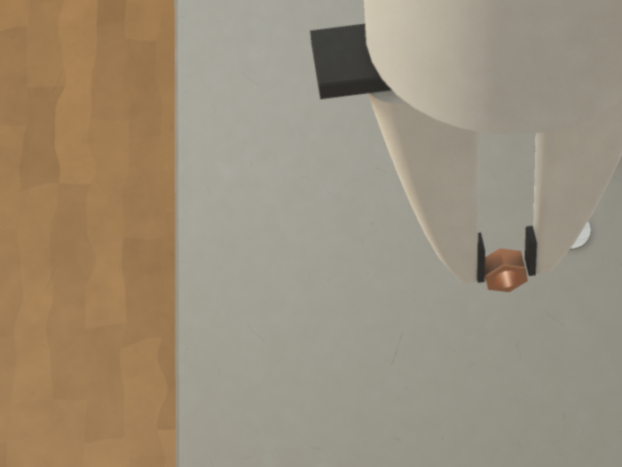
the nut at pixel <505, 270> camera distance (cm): 56.1
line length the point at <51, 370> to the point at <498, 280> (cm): 118.3
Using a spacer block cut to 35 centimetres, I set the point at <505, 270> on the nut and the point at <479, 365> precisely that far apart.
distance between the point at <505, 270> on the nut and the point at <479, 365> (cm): 35
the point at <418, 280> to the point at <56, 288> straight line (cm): 88.2
